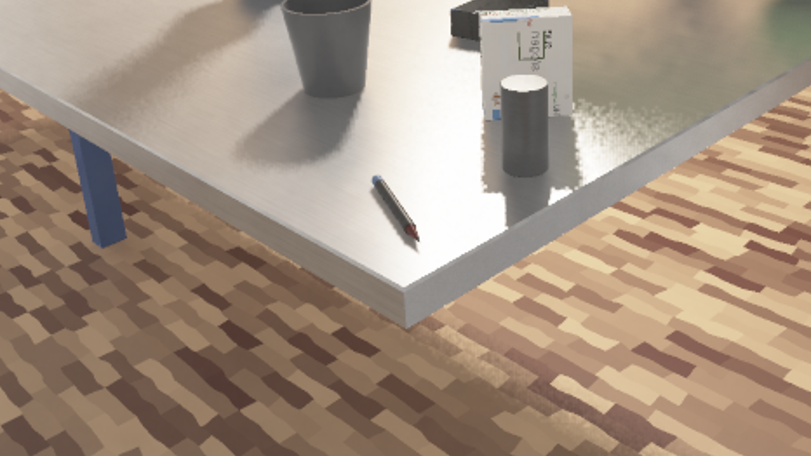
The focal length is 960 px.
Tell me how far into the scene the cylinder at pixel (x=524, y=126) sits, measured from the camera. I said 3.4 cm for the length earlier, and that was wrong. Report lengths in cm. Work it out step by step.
Physical size ≈ 7.3 cm
Endpoints: (523, 75), (523, 176)
Size in pixels = 176 − 75 = 101 px
Depth = focal length × physical size ÷ size in pixels = 960 × 7.3 ÷ 101 = 69.4 cm
